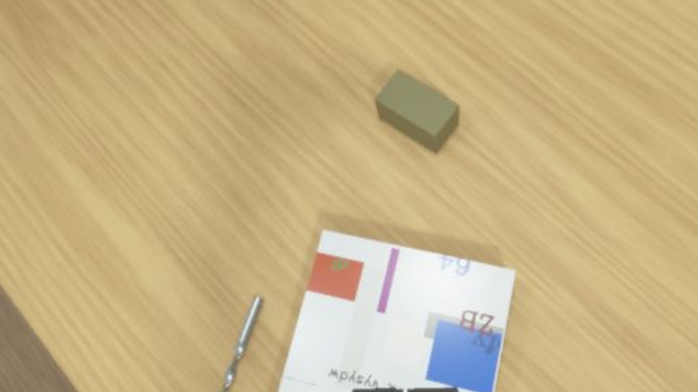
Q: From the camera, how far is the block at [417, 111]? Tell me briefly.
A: About 453 millimetres.
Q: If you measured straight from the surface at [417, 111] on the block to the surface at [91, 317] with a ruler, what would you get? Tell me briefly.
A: Just about 281 millimetres.
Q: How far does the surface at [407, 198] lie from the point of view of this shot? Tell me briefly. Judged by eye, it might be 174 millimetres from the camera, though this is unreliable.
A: About 467 millimetres from the camera.
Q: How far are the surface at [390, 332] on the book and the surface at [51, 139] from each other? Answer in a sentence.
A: I'd say 326 millimetres.
